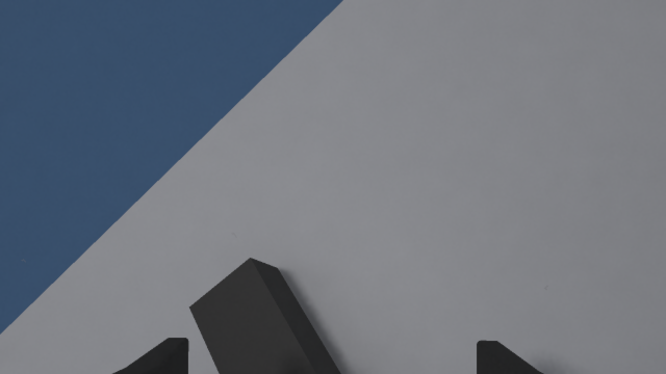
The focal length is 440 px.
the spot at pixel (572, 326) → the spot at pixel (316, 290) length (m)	0.096
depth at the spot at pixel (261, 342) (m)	0.163
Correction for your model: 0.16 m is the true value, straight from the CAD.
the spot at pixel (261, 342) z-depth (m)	0.16
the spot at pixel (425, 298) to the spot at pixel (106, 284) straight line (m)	0.161
